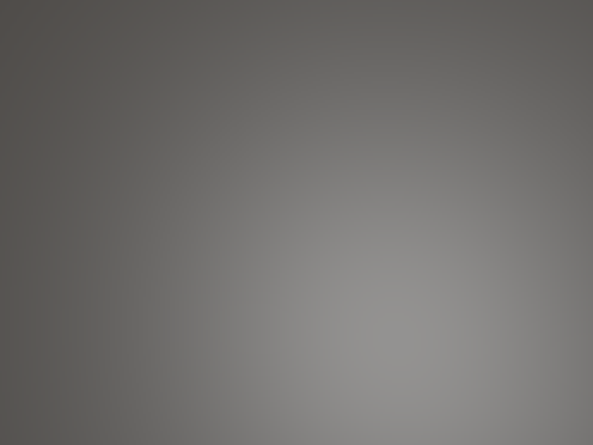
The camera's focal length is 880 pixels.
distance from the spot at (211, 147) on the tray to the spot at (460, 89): 8.1 cm
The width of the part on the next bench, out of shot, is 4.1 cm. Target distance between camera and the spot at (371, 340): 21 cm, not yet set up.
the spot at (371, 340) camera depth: 30.6 cm
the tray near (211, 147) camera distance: 28.2 cm
